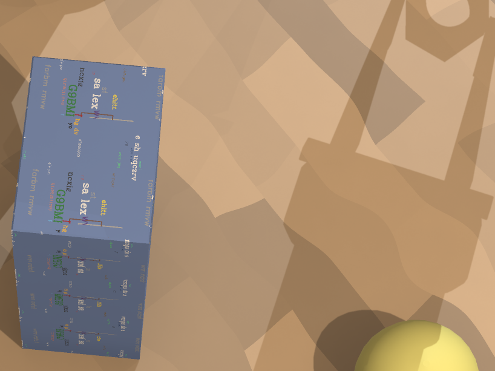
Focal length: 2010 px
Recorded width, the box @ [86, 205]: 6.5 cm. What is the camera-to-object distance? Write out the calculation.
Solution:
Actual size ≈ 6.5 cm (from the question)
Endpoints: (14, 200), (153, 214)
Apparent size = √((153 - 14)² + (214 - 200)²) = 140 px
Depth = focal length · actual size / apparent size = 2010 · 6.5 / 140 = 93.3 cm
